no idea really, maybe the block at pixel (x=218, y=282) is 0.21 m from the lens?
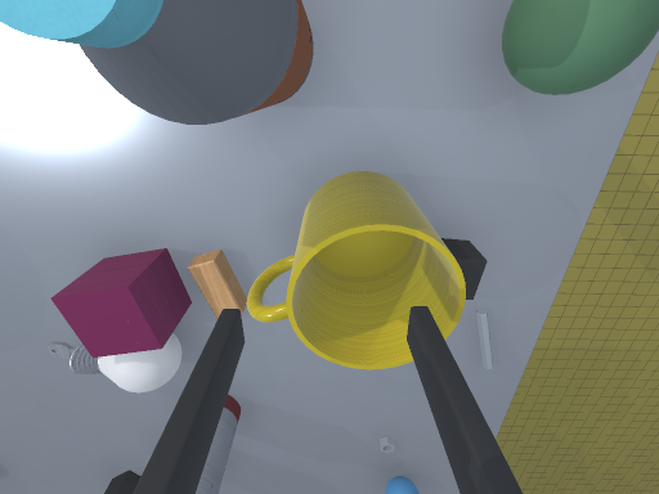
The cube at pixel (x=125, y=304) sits 0.215 m from the camera.
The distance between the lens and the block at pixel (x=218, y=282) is 0.249 m.
